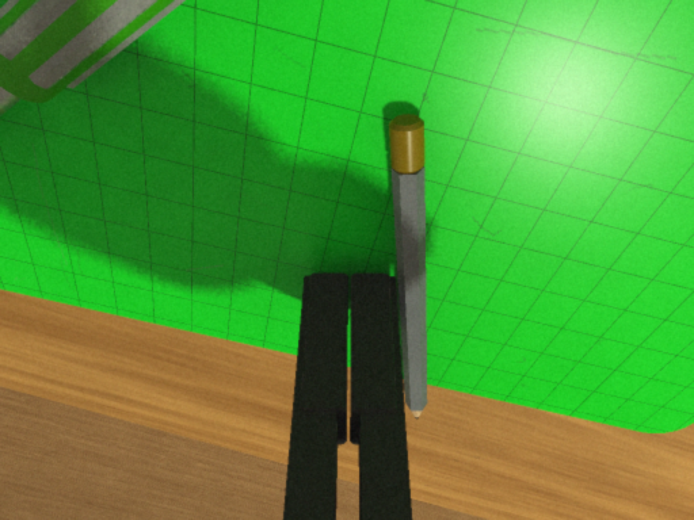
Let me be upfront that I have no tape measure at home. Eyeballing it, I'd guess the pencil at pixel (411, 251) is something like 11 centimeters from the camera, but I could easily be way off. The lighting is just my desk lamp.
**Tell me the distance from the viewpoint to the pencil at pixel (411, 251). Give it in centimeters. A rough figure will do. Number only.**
13

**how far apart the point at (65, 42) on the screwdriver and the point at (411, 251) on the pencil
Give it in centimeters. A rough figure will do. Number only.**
9

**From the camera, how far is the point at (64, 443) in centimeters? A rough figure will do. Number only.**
174

